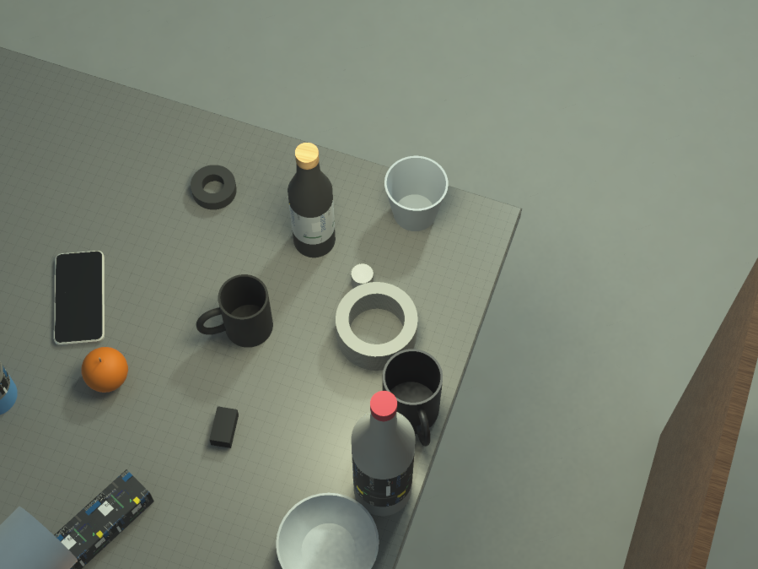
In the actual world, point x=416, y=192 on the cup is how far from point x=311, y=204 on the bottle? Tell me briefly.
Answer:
About 0.7 feet.
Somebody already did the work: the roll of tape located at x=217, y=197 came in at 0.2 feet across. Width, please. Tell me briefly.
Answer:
0.2 feet
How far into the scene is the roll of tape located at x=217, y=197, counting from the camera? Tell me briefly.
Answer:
6.1 feet.
